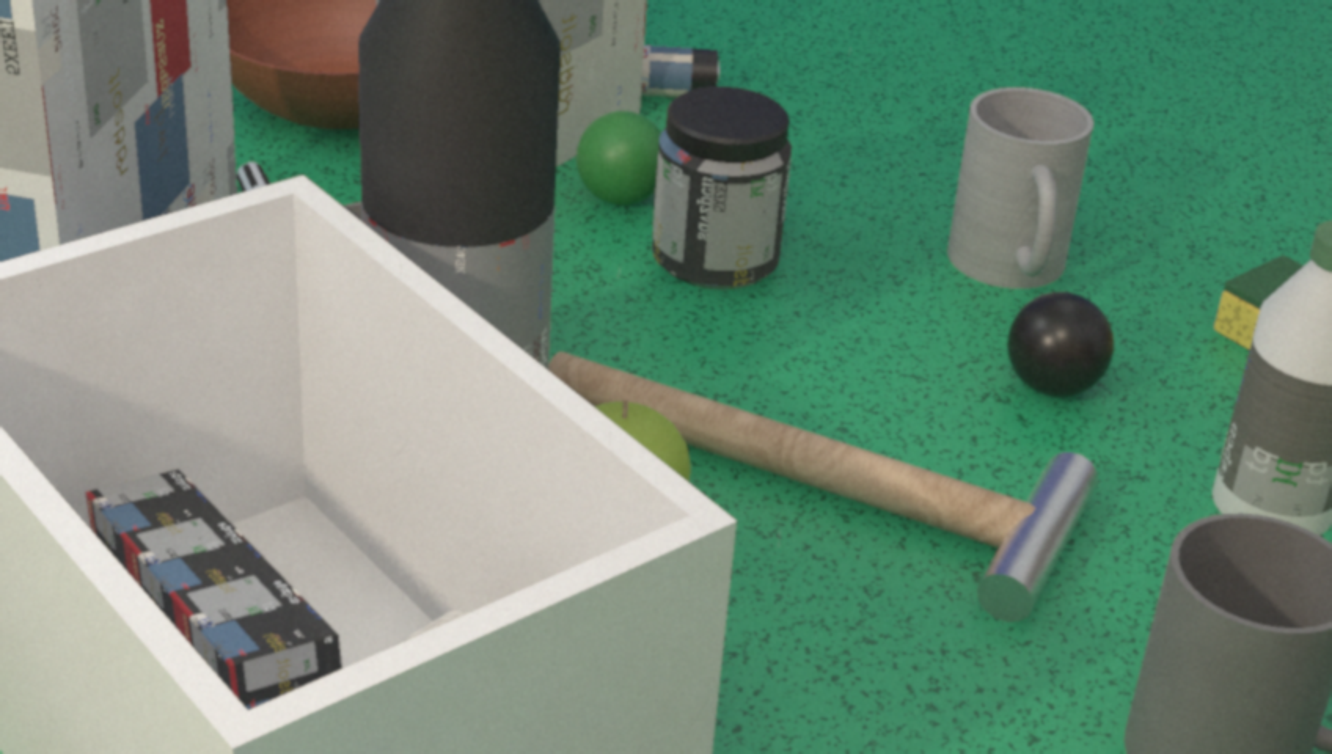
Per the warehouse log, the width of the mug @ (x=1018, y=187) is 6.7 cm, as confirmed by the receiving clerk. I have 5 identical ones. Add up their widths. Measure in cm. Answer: Going by the figure you gave, it's 33.5 cm.
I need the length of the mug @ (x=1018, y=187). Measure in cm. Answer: It's 11.6 cm long.
